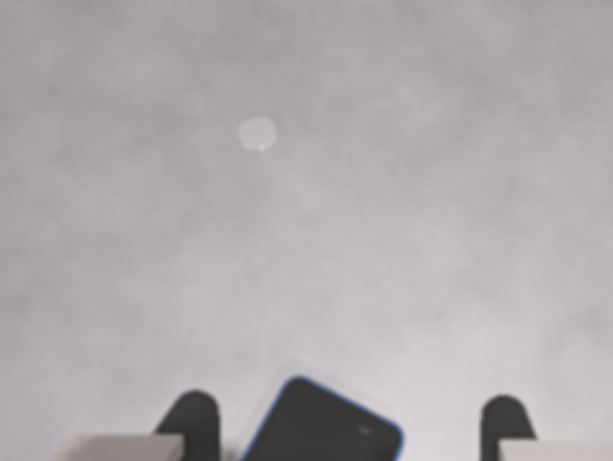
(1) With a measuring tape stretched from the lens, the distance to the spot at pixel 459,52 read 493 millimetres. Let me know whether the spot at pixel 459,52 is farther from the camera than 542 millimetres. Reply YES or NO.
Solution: NO.
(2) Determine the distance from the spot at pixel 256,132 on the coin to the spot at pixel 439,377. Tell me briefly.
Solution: It comes to 189 millimetres.
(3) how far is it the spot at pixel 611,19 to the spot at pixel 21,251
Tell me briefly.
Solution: Straight line: 415 millimetres.
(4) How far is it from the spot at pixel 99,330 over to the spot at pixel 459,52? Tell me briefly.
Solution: Straight line: 288 millimetres.
